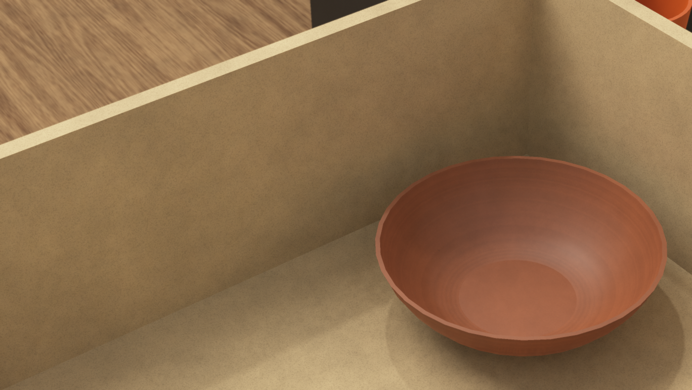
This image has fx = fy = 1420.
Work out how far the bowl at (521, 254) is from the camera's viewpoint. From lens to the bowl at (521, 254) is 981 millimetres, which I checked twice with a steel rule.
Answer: The stated value is 981 millimetres.
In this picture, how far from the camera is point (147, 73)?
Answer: Depth: 2663 millimetres.
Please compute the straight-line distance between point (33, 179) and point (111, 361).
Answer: Straight line: 147 millimetres.
